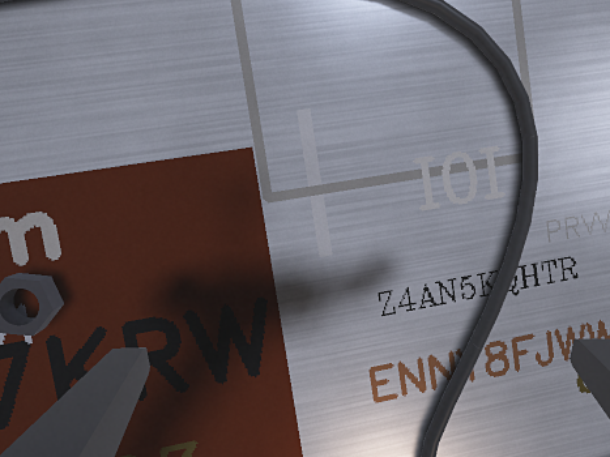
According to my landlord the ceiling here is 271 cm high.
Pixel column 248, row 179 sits 18 cm from the camera.
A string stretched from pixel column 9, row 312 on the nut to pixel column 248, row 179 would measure 10 cm.
